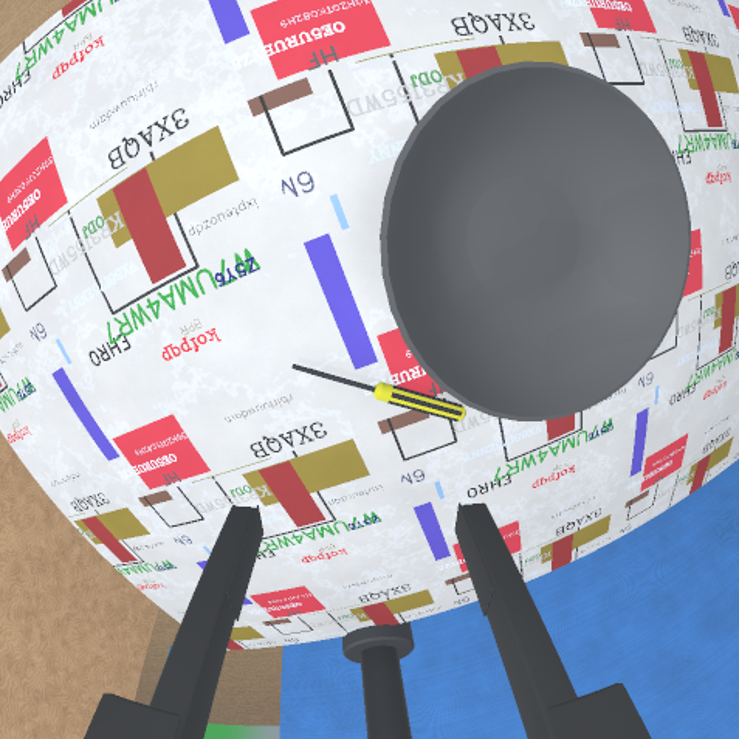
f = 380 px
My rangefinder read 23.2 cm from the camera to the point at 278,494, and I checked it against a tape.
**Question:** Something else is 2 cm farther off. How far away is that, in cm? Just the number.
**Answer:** 25.2

